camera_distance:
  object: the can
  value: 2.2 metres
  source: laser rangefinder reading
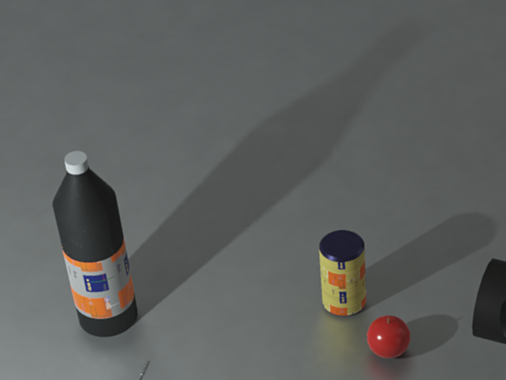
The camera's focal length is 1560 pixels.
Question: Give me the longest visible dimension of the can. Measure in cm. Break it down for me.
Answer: Distance from the camera ≈ 220.0 cm (as stated)
Edge pixels: (341, 230), (344, 315)
Apparent size = √((344 − 341)² + (315 − 230)²) = 85 px
Actual size = distance from the camera × apparent size ÷ focal length = 220.0 × 85 ÷ 1560 = 12.0 cm
